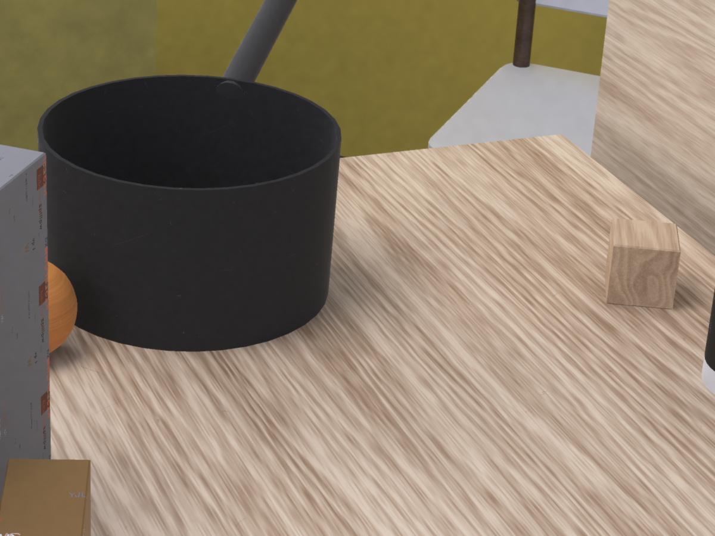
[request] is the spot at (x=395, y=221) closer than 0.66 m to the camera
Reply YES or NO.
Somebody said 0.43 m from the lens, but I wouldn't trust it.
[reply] NO
